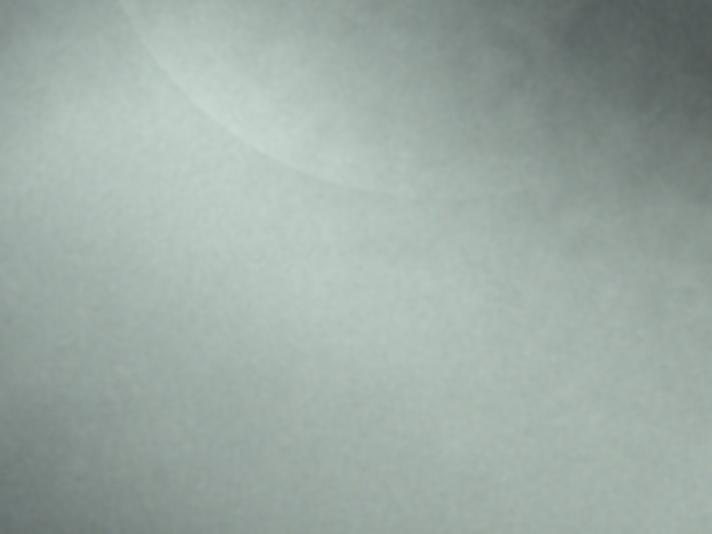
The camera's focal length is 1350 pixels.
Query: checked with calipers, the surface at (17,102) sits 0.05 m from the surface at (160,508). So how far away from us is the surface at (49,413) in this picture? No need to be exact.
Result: Depth: 0.15 m.
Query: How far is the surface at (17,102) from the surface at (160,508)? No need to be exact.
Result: It comes to 0.05 m.
